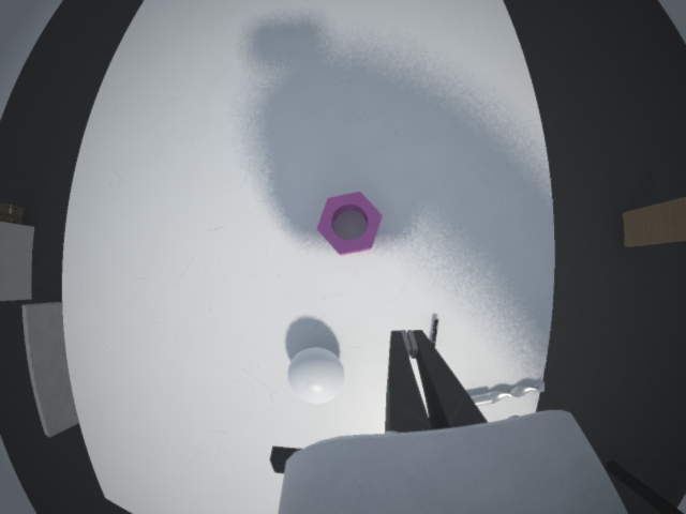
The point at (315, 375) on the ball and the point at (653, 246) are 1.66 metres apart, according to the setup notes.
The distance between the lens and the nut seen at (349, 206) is 0.15 metres.
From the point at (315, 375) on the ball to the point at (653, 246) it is 1.66 metres.
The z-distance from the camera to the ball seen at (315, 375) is 0.13 metres.
